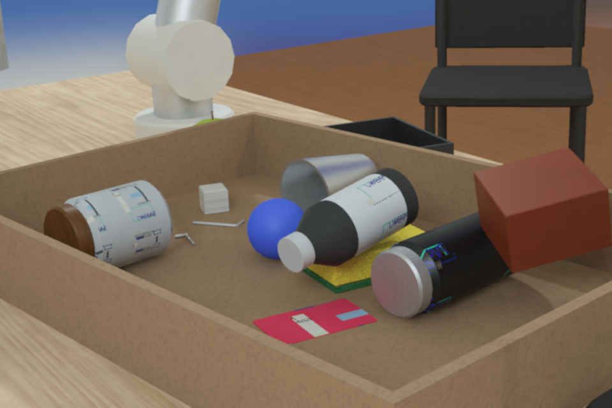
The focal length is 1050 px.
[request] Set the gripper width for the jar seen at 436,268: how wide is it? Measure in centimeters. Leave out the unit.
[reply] 5.9
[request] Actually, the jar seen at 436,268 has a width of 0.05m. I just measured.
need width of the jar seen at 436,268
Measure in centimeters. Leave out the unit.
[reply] 5
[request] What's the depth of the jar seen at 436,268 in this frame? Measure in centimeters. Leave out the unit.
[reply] 68.9
